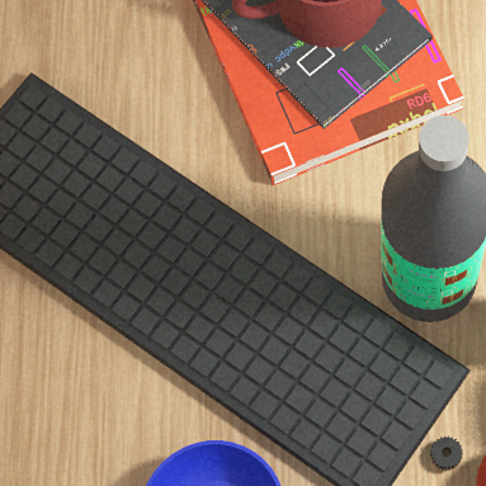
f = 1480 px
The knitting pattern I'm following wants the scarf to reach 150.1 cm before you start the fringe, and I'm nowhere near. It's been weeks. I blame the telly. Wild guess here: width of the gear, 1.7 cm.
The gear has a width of 2.4 cm.
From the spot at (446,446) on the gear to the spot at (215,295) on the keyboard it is 21.3 cm.
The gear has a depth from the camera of 112 cm.
